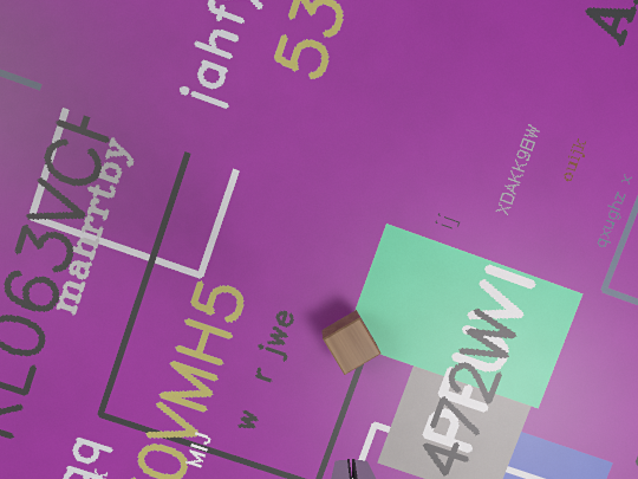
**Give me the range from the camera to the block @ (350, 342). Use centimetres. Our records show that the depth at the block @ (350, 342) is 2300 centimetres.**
It looks closer to 24.2 centimetres, so I'd double-check that 2300 centimetres.

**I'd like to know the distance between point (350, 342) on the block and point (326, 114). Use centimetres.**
11 centimetres

